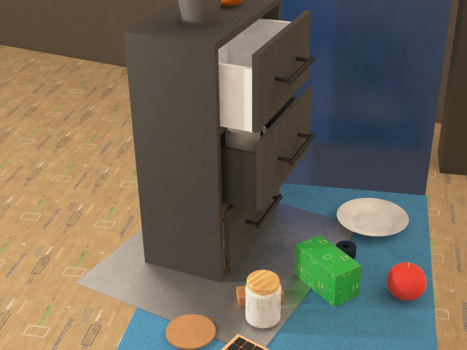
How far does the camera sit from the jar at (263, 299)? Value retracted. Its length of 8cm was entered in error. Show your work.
Actual size: about 10.6 cm
Opposite edges: (263, 270), (263, 328)
Size in the image = 328 - 270 = 58 px
Focal length: about 720 px
Depth = focal length * actual size / size in the image = 720 * 10.6 / 58 = 131.6 cm
